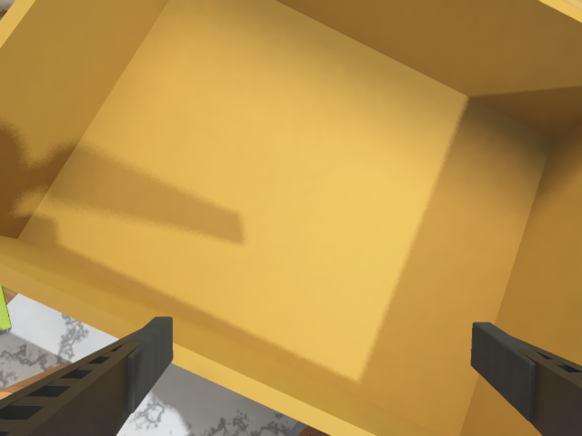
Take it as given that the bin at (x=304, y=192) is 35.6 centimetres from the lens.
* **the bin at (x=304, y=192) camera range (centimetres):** 35.6
